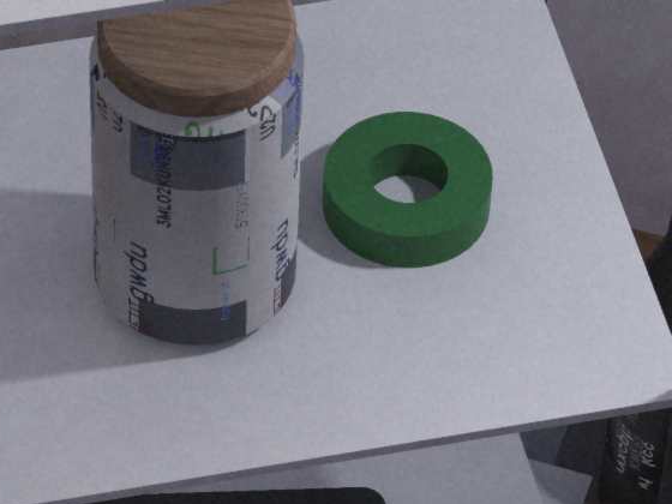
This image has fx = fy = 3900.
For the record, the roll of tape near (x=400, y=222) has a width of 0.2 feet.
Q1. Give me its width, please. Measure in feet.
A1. 0.2 feet

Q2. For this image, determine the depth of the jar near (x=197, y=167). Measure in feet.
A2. approximately 4.3 feet

